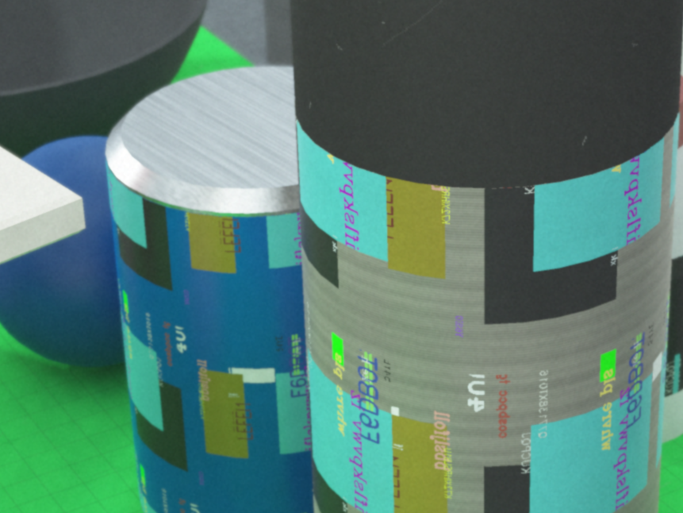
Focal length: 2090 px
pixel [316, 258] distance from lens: 41 cm
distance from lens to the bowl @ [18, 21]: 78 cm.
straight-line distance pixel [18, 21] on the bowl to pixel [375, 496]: 40 cm
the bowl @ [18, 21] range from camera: 78 cm
